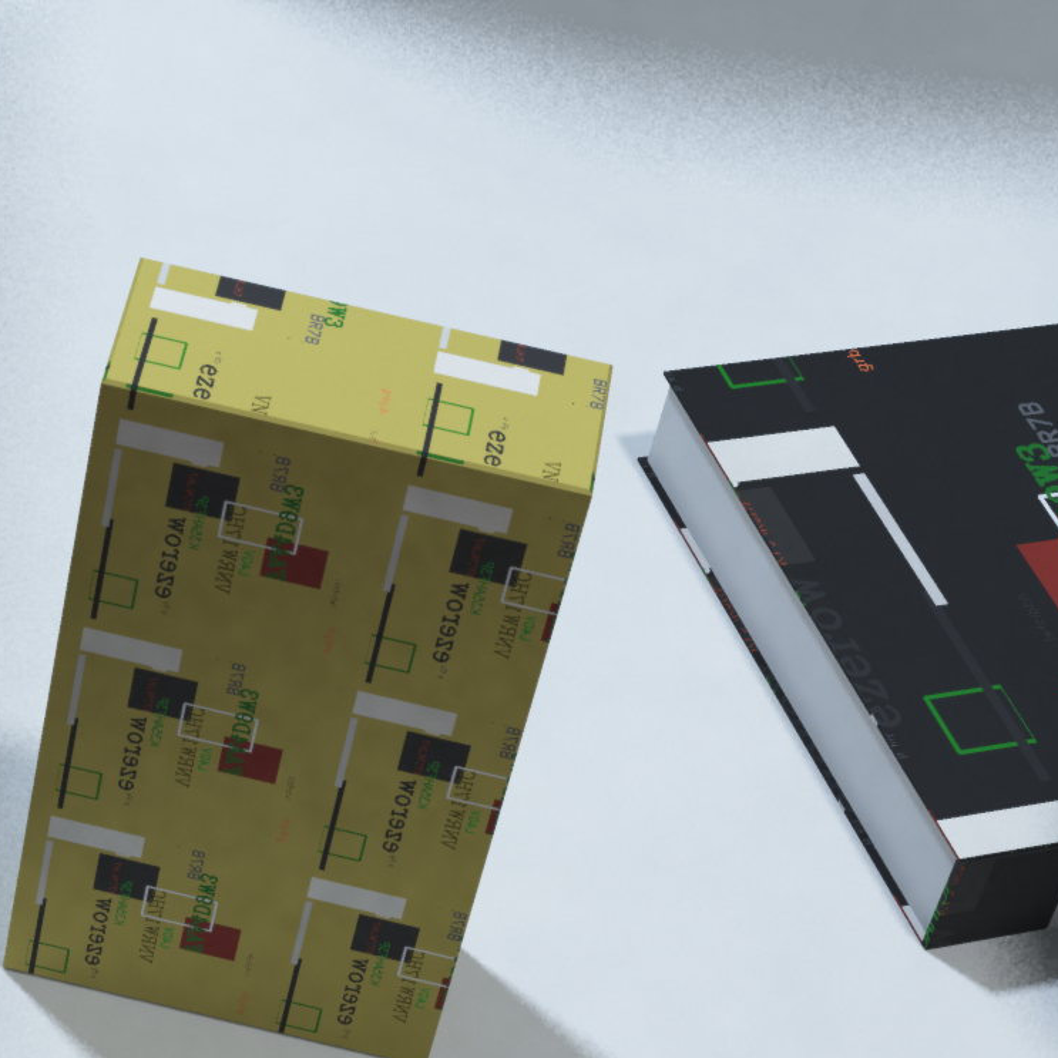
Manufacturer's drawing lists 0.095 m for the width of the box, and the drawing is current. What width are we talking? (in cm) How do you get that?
Actual size ≈ 9.5 cm (your figure)
There's nothing to calculate: the width is 9.5 cm.
